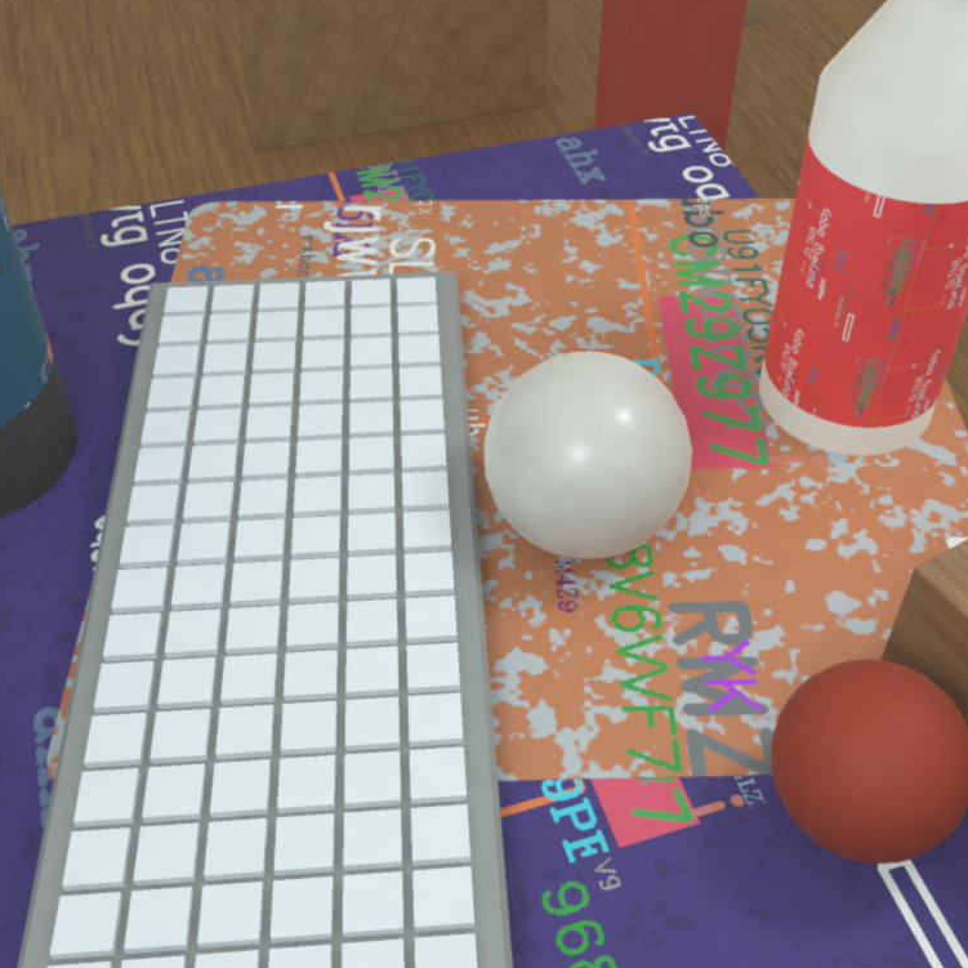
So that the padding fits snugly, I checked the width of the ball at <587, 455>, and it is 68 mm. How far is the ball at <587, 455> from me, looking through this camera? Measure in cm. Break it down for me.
True size = 6.8 cm (as stated)
Endpoints: (485, 455), (691, 455)
Apparent size = 691 - 485 = 206 px
Focal length ≈ 1270 px
Distance = focal length * true size / apparent size = 1270 * 6.8 / 206 = 41.9 cm
